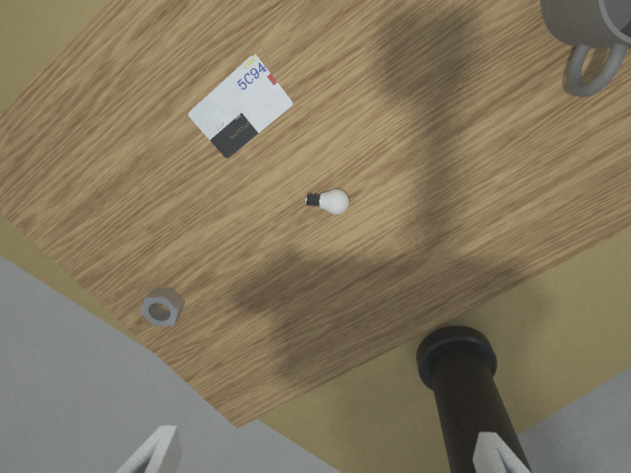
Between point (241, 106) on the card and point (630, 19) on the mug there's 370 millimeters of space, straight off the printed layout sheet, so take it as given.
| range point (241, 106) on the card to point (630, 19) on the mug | 370 millimeters |
